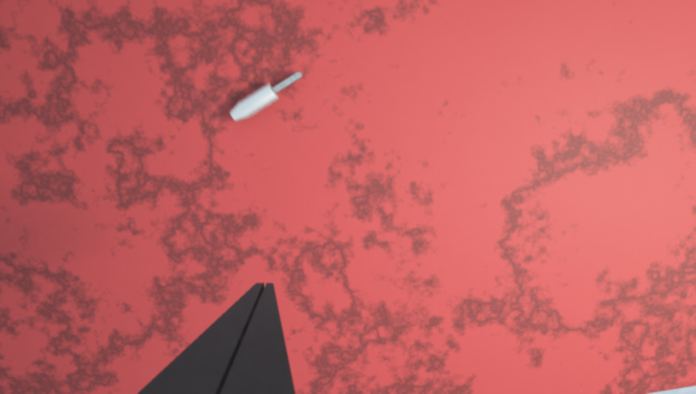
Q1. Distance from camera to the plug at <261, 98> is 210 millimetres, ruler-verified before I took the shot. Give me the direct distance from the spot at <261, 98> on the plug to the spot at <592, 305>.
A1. Around 225 millimetres

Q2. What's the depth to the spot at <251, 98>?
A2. Around 210 millimetres

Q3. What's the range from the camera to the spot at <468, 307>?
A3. Around 244 millimetres

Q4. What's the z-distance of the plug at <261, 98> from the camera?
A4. 210 millimetres

